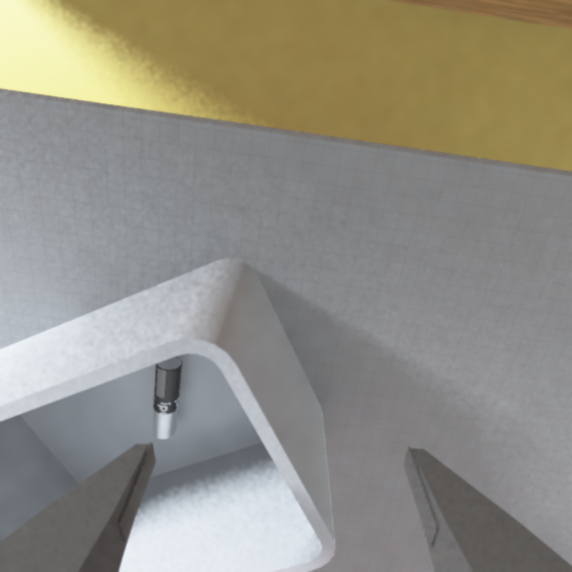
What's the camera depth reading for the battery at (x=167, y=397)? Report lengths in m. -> 0.216 metres
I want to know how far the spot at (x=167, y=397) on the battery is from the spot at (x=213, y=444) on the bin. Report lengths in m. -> 0.054 metres
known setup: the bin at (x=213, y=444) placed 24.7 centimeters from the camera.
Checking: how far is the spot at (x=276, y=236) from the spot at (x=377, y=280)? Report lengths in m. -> 0.059 metres
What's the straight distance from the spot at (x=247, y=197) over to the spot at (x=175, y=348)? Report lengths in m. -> 0.092 metres
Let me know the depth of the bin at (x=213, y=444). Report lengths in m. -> 0.247 metres
